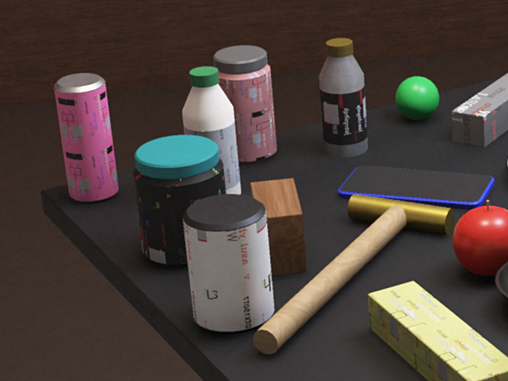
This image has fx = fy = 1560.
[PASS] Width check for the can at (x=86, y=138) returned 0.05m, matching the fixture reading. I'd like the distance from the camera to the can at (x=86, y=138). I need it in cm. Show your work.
True size ≈ 5.0 cm (from the question)
Edge pixels: (61, 141), (111, 134)
Size in the image = √((111 - 61)² + (141 - 134)²) = 50 px
Depth = focal length · true size / size in the image = 1560 · 5.0 / 50 = 156.0 cm
